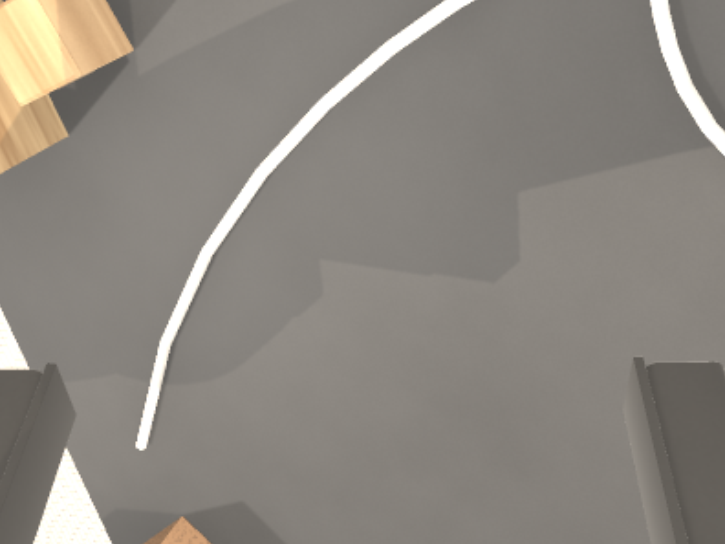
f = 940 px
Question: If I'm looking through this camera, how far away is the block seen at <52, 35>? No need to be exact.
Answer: 22 cm.

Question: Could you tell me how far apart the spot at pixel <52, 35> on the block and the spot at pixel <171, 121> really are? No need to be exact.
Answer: 4 cm.

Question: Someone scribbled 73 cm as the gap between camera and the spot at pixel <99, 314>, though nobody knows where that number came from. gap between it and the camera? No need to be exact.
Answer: 30 cm.

